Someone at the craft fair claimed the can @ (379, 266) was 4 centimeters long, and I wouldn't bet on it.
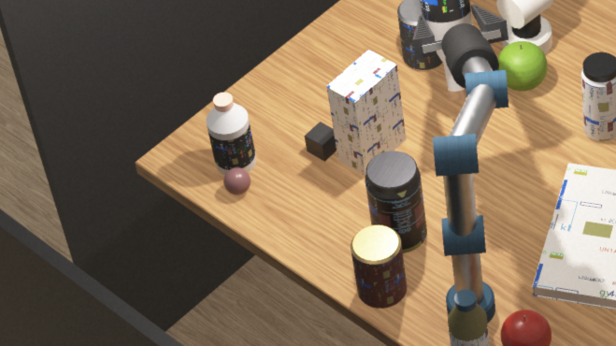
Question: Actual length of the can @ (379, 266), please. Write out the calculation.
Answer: Distance ≈ 297.0 cm
Edge pixels: (372, 225), (385, 307)
Span in pixels = √((385 − 372)² + (307 − 225)²) = 83 px
Focal length ≈ 2030 px
Real span = distance × span in pixels ÷ focal length = 297.0 × 83 ÷ 2030 = 12.1 cm
